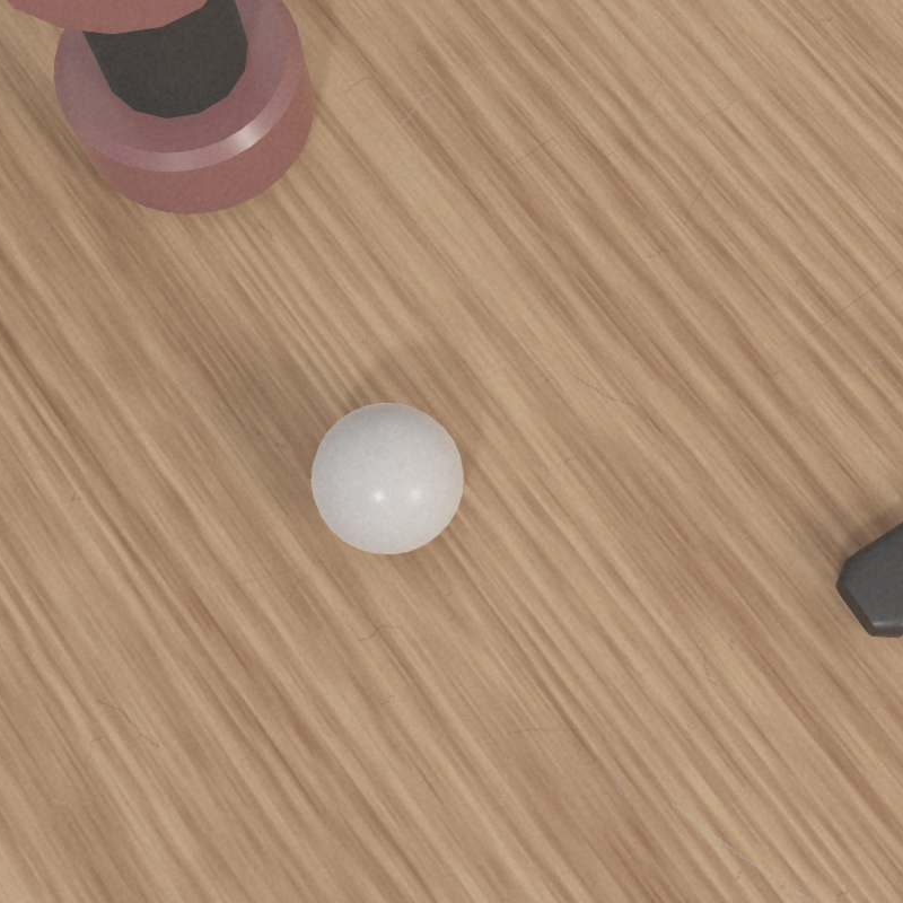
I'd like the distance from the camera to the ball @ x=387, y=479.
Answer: 0.391 meters
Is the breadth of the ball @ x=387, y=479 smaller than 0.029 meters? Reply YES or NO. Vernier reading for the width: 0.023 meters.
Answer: YES
